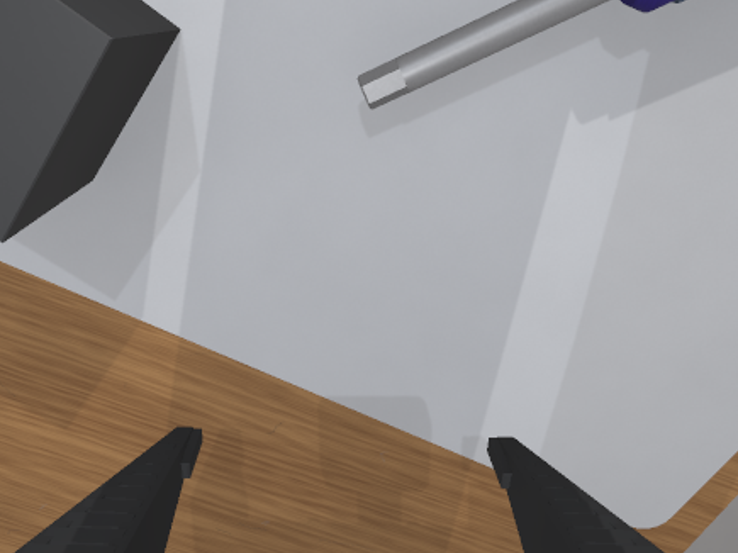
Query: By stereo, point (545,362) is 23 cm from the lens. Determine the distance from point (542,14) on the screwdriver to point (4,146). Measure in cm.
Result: The distance from point (542,14) on the screwdriver to point (4,146) is 14 centimetres.
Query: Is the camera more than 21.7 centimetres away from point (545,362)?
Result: Yes
